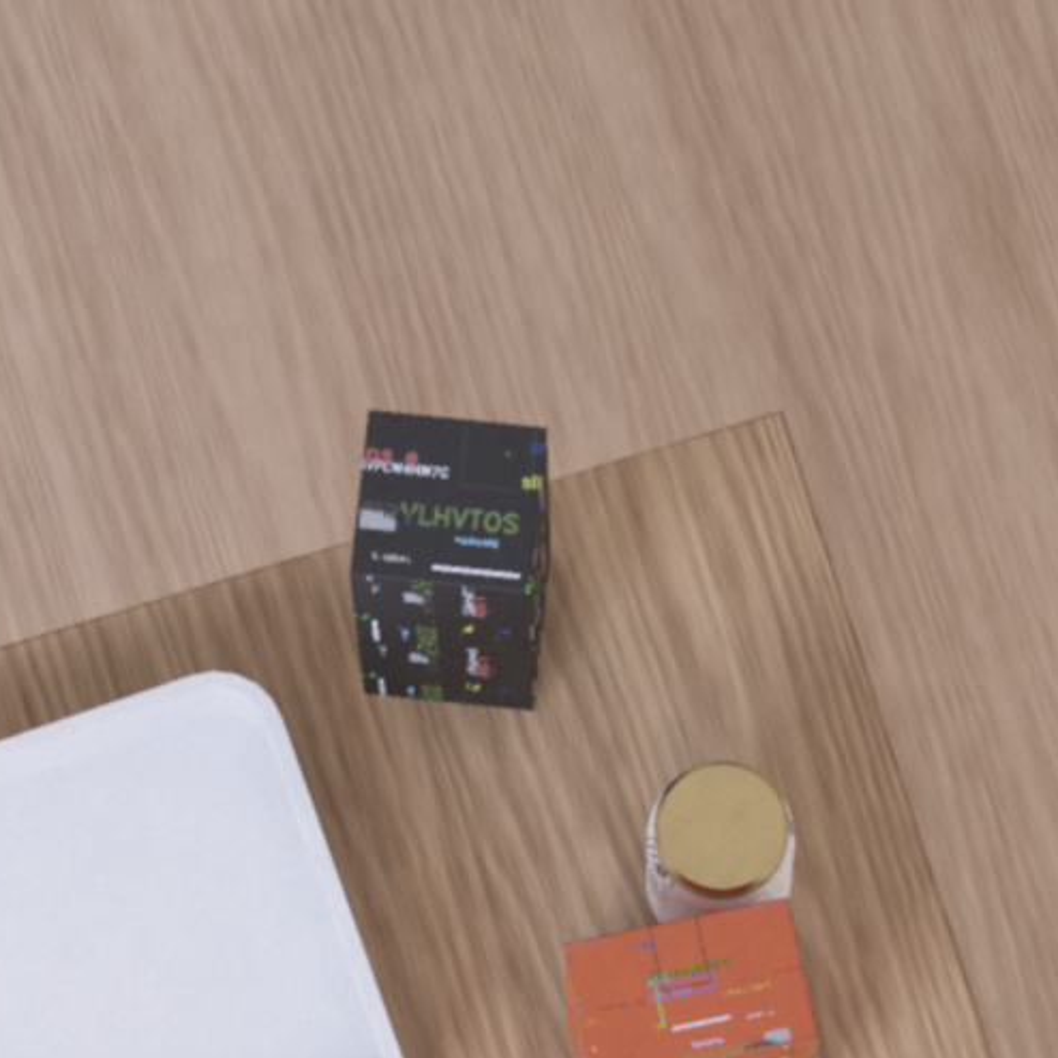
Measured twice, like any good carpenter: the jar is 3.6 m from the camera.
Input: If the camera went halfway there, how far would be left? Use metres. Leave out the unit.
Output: 1.8
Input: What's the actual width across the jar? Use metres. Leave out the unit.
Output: 0.06
